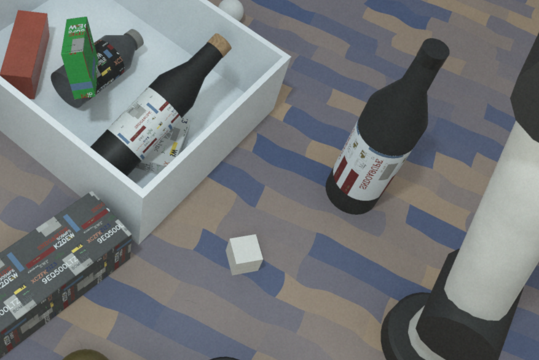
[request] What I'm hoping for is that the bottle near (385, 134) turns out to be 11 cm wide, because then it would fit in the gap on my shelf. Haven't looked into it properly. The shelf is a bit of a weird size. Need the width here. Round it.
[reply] approx. 7 cm
